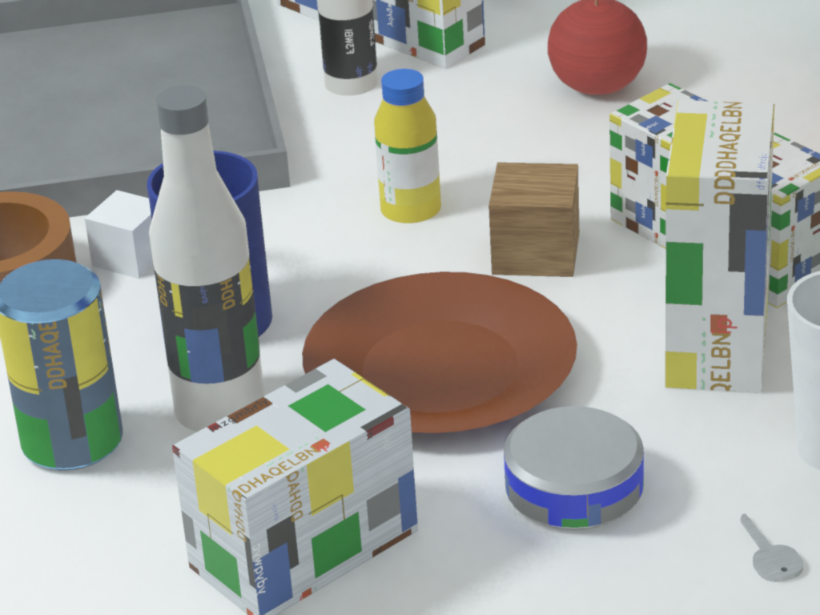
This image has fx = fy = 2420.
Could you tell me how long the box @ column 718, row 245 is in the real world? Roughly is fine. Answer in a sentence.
The span of the box @ column 718, row 245 along its longest direction is 0.2 m.
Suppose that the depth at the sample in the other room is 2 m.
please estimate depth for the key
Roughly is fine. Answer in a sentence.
The distance from the camera to the key is 1.4 m.
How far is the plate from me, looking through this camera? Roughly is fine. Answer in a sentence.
In camera coordinates, the plate has a depth of 1.6 m.
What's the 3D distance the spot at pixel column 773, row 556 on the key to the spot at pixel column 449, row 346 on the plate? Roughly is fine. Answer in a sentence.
Going straight from the spot at pixel column 773, row 556 on the key to the spot at pixel column 449, row 346 on the plate covers 0.3 m.
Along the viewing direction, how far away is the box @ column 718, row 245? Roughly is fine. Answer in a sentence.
The box @ column 718, row 245 sits 1.5 m from the camera.
